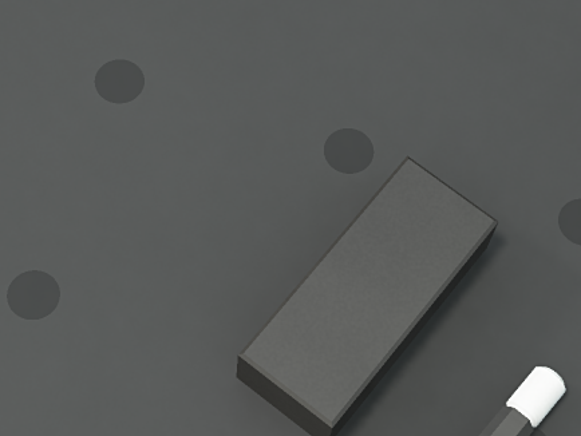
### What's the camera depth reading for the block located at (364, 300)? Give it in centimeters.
32.7

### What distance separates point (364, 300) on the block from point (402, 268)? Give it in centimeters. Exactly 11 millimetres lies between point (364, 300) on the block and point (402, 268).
1.1

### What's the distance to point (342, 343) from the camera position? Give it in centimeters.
33.1

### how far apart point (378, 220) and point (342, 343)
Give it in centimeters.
2.9

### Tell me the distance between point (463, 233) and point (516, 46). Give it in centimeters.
6.1

